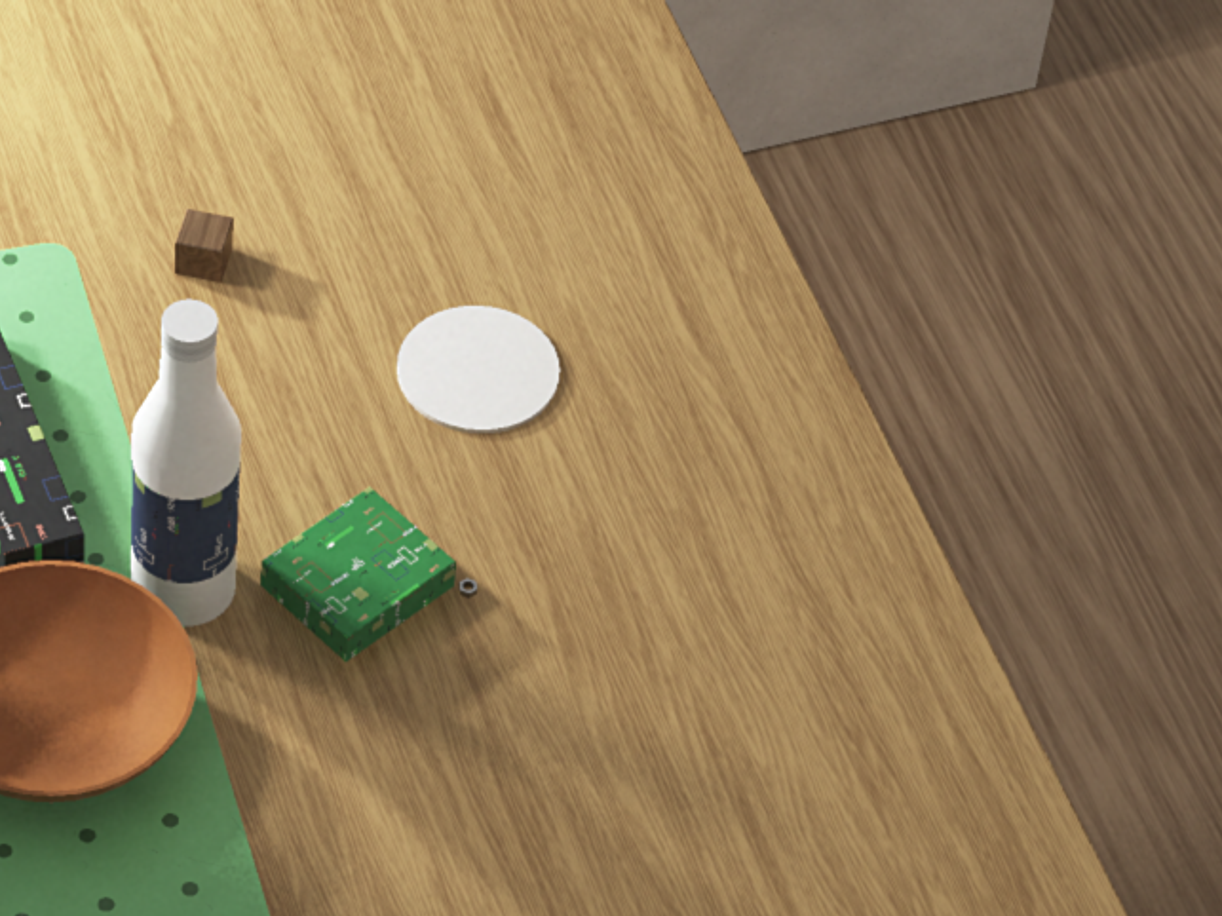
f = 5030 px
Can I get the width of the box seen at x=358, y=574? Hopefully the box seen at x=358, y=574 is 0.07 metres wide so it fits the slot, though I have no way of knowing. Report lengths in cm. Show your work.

Distance from the camera ~ 286.4 cm
Opposite edges: (295, 617), (418, 530)
Apparent span = sqrt((418 - 295)**2 + (617 - 530)**2) = 151 px
True span = distance from the camera * apparent span / focal length = 286.4 * 151 / 5030 = 8.6 cm
